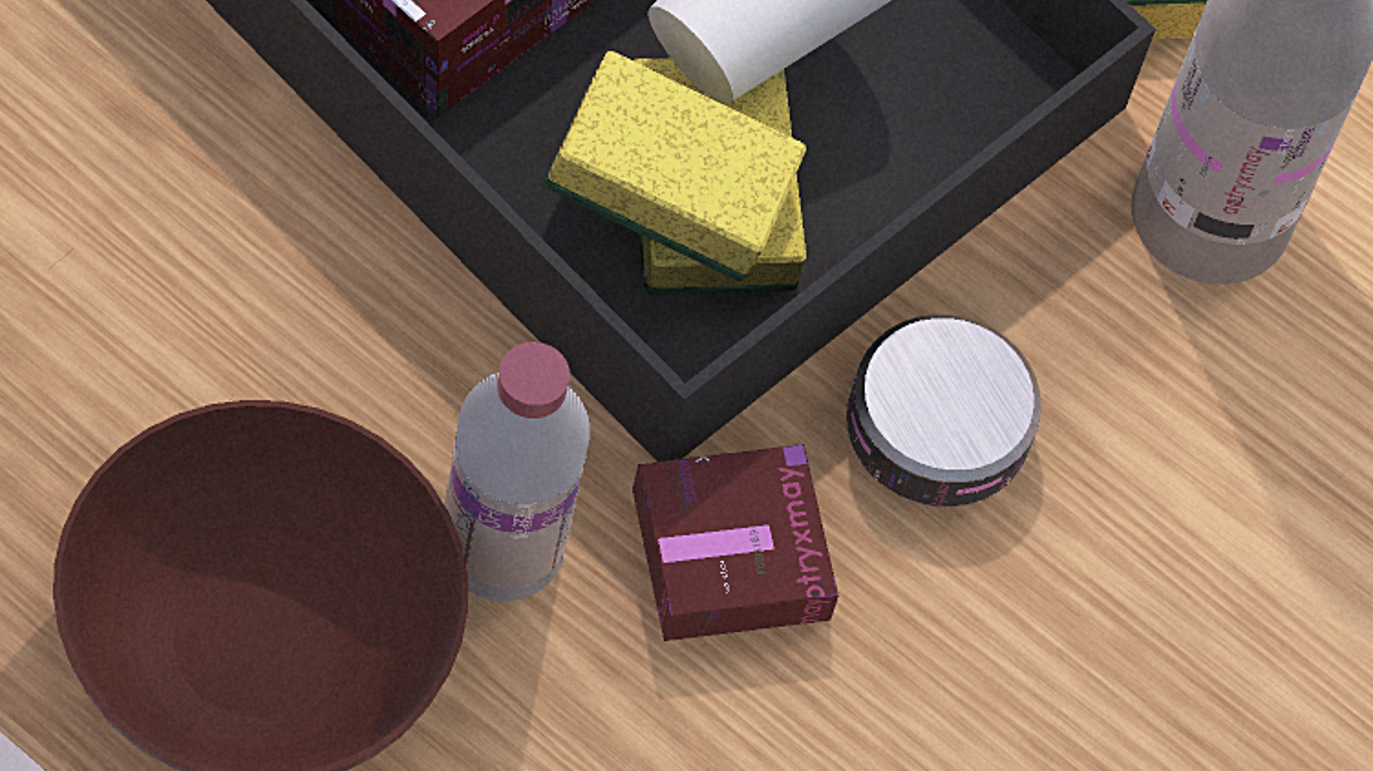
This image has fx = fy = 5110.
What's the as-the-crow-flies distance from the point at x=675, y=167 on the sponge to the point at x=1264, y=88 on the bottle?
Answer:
0.27 meters
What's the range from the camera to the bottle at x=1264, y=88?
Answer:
2.24 meters
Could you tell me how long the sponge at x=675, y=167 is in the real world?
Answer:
0.1 meters
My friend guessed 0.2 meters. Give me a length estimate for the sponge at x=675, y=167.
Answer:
0.1 meters
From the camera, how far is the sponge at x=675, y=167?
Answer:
2.33 meters
